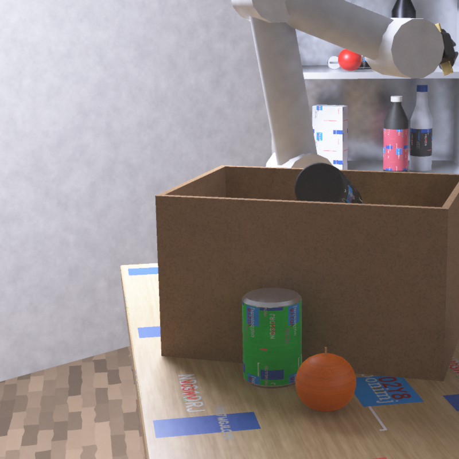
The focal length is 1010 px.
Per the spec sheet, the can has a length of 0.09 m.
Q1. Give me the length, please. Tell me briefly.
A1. 0.09 m.

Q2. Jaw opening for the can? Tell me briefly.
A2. 0.05 m wide.

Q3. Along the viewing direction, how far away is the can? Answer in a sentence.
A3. That's 0.9 m.

